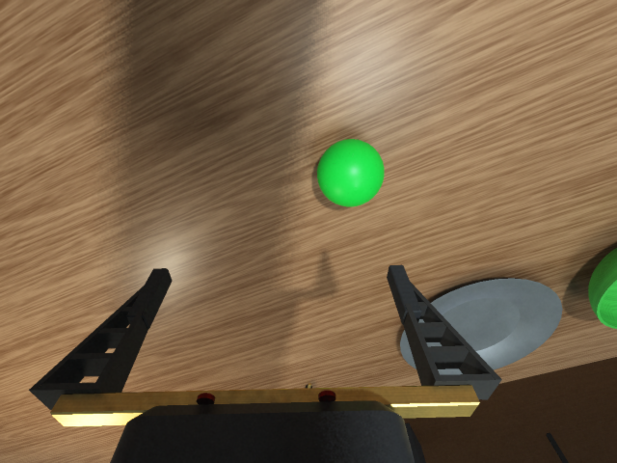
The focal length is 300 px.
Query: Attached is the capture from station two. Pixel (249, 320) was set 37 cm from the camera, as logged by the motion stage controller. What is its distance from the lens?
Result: 37 cm.
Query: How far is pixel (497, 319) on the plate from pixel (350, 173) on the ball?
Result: 31.1 cm
